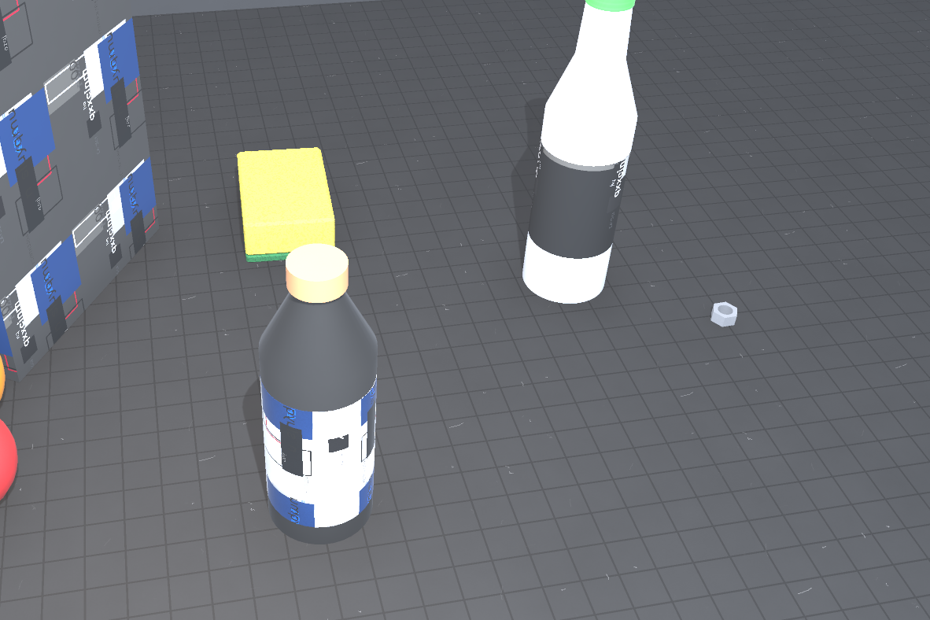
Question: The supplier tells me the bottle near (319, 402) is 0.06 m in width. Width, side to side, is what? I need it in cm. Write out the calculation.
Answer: Physical span ≈ 6.0 cm (your figure)
There's nothing to calculate: the width is 6.0 cm.
